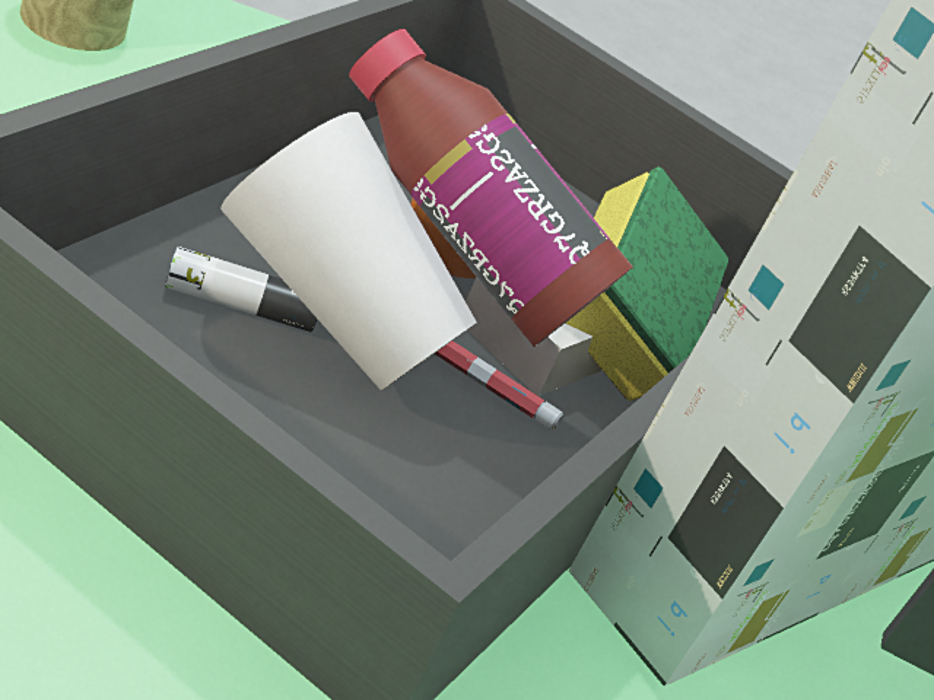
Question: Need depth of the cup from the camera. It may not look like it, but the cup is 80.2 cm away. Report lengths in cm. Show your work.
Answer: Distance = 80.2 cm (your figure)
So the depth is 80.2 cm.
